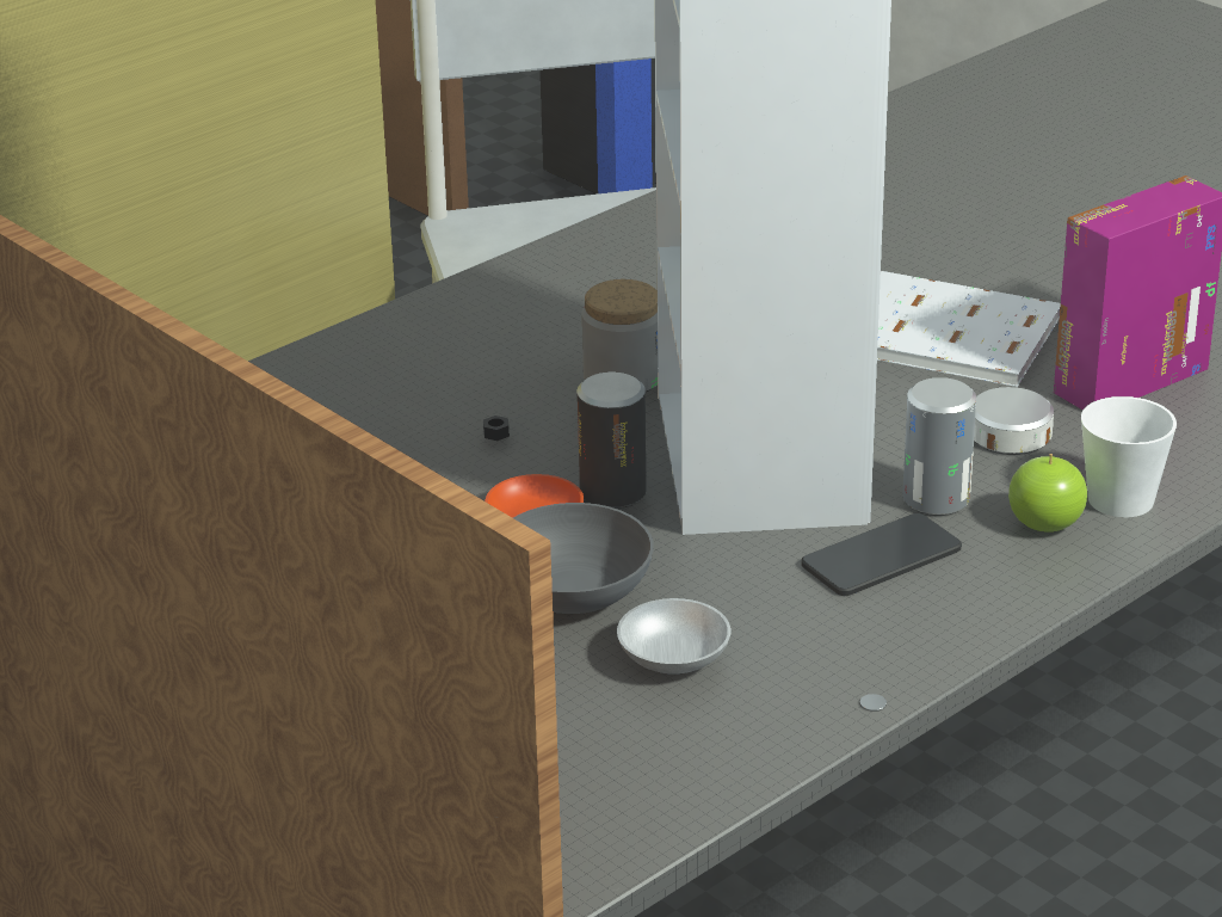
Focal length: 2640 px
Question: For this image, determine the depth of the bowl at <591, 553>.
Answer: Approximately 2.51 metres.

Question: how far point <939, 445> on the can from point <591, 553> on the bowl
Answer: It comes to 0.35 metres.

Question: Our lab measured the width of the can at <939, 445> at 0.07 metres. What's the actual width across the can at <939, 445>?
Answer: The answer is 0.07 metres.

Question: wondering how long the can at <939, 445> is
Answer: It's 0.14 metres long.

